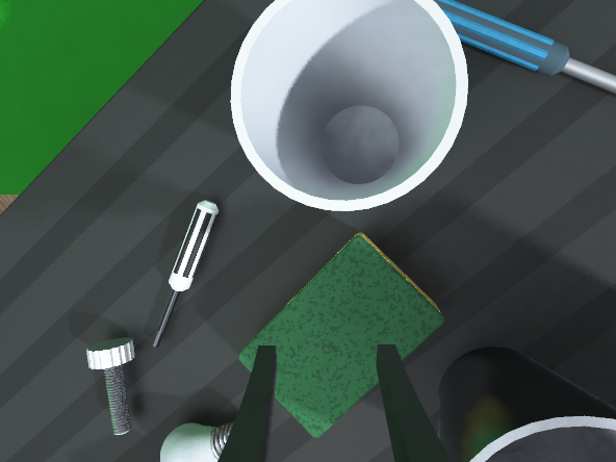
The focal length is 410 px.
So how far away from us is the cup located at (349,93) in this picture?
About 193 mm from the camera.
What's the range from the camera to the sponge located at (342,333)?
Maybe 195 mm.
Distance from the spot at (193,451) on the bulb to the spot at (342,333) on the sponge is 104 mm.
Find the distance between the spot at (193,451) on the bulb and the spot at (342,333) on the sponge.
I get 104 mm.
